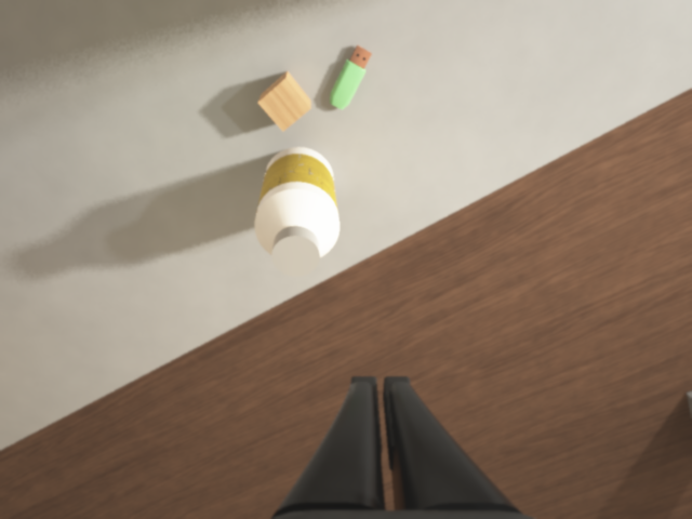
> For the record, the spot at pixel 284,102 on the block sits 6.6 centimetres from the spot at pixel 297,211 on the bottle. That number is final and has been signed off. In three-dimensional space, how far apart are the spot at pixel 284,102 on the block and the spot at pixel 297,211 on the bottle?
6.6 centimetres.
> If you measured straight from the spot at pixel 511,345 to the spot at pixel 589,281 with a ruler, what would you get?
22.5 centimetres.
